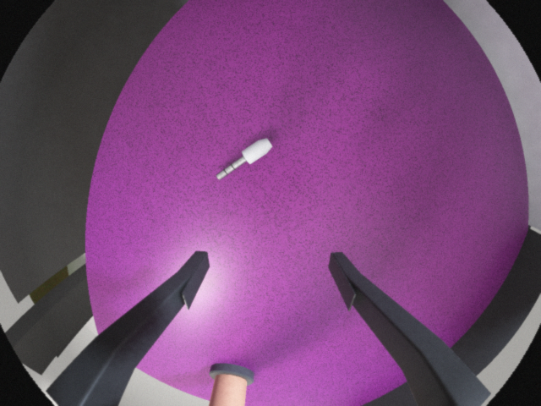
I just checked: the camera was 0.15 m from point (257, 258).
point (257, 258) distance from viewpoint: 0.15 m.
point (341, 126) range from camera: 0.12 m.
